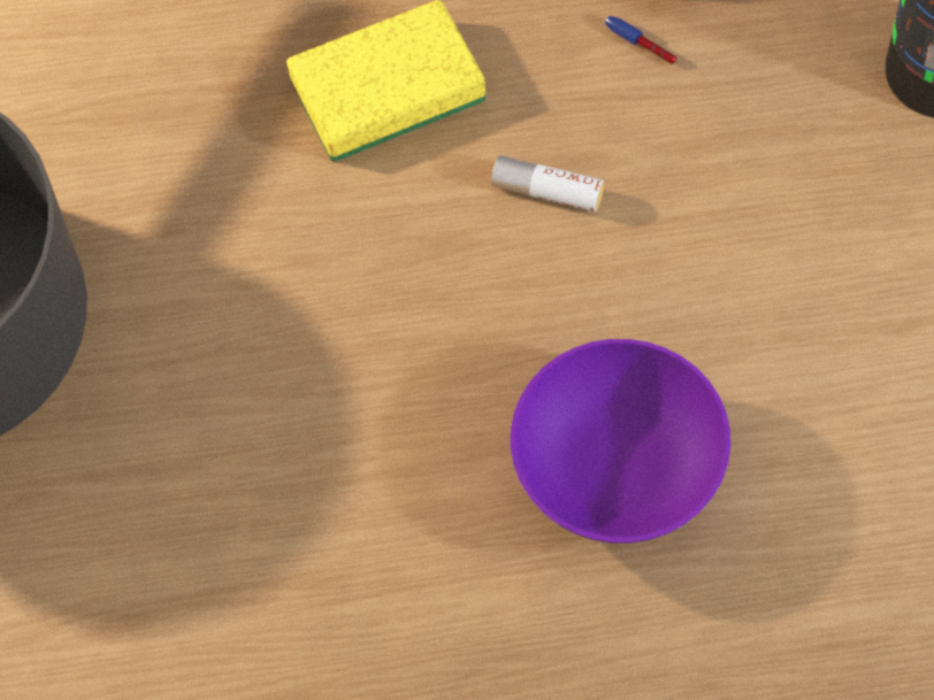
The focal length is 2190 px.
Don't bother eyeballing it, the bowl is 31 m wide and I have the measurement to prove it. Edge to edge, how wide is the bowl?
I think there's been a mix-up: it looks like 0.13 m, not 31 m.
